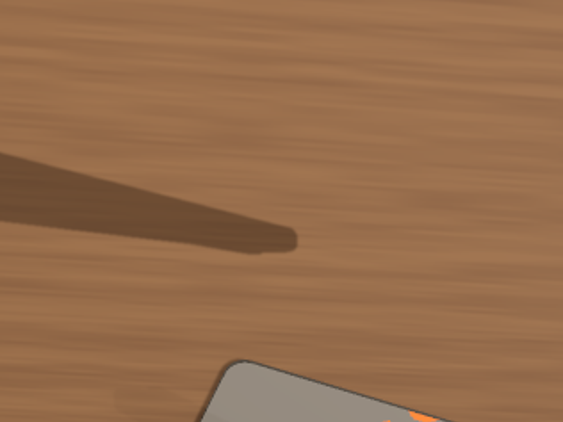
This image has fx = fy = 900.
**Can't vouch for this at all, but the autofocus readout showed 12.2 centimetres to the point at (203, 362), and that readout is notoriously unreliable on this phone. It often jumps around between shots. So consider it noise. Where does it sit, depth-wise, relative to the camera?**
~14.5 centimetres

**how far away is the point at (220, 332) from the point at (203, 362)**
~0.6 centimetres

